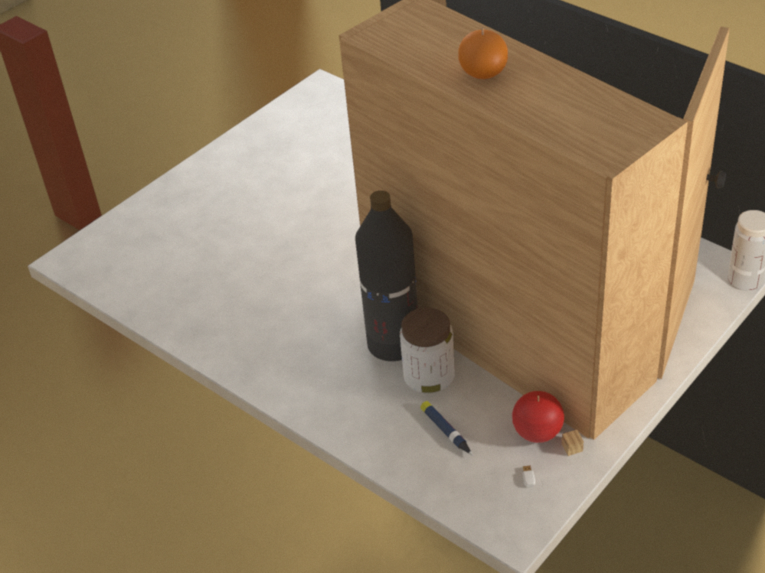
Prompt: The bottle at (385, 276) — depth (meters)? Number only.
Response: 1.88

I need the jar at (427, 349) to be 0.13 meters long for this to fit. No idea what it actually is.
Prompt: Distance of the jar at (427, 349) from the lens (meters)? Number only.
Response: 1.88

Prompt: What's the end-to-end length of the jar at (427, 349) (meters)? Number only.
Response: 0.14

